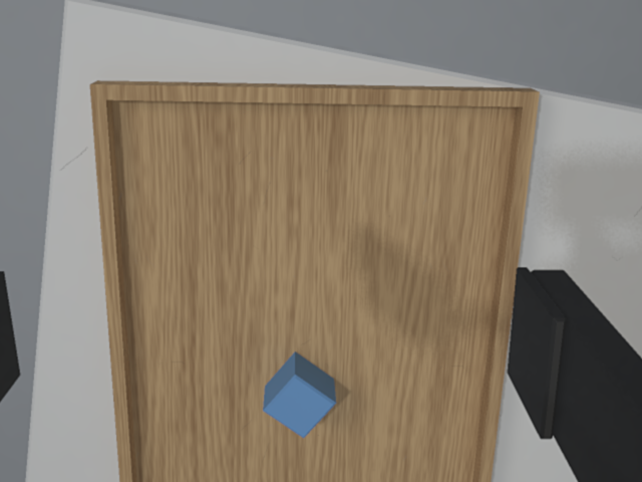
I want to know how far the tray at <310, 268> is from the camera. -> Approx. 0.388 m
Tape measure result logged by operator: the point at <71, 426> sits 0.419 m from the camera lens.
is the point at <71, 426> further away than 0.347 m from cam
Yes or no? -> Yes
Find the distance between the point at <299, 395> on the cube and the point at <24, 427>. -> Approx. 1.236 m
